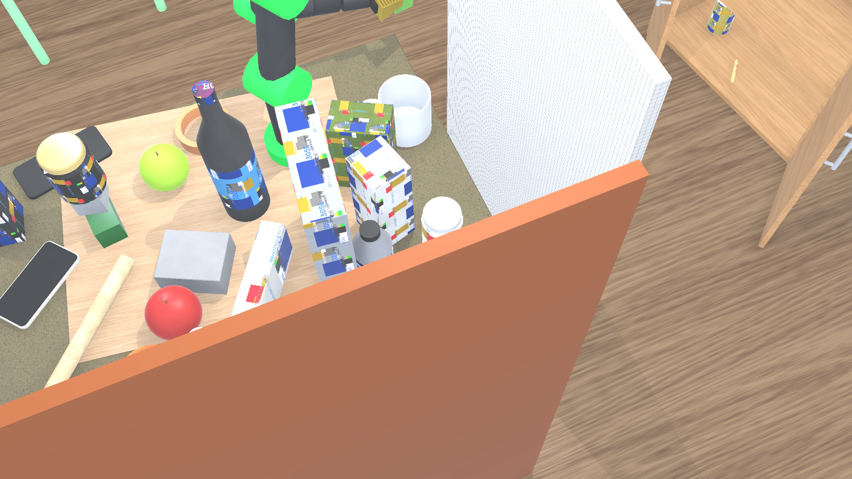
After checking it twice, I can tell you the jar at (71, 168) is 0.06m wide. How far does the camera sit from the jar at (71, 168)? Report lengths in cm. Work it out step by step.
Physical size ≈ 6.0 cm, as given
Endpoints: (51, 183), (91, 153)
Size in the image = √((91 − 51)² + (183 − 153)²) = 50 px
Focal length ≈ 850 px
Distance = focal length × physical size / size in the image = 850 × 6.0 / 50 = 102.0 cm
